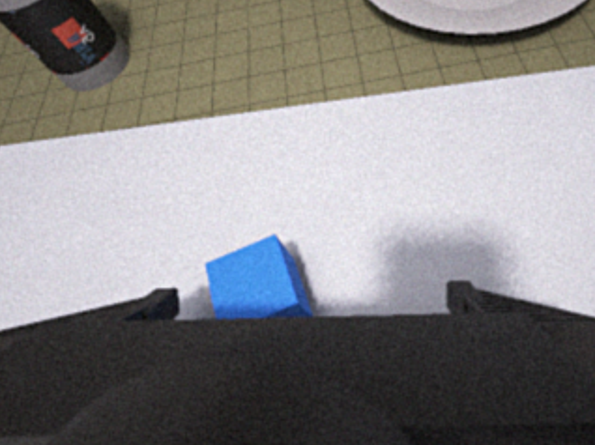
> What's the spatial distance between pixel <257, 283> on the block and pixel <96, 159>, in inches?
5.8
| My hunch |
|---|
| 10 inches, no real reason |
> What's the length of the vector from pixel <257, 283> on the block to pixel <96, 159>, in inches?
5.8
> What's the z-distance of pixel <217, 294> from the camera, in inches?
6.9
